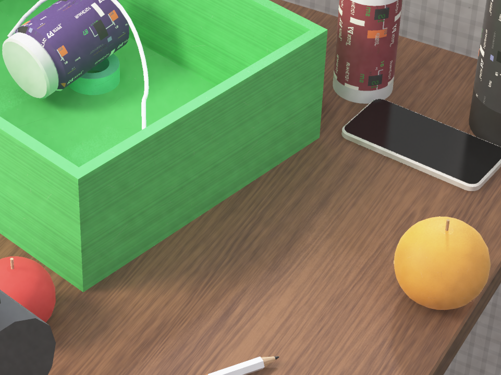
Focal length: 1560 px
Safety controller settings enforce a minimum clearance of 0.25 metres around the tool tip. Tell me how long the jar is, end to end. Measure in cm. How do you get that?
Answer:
Distance ≈ 147.4 cm
Edges: (13, 77), (115, 4)
Size in the image = √((115 - 13)² + (77 - 4)²) = 125 px
Actual size = distance × size in the image / focal length = 147.4 × 125 / 1560 = 11.8 cm
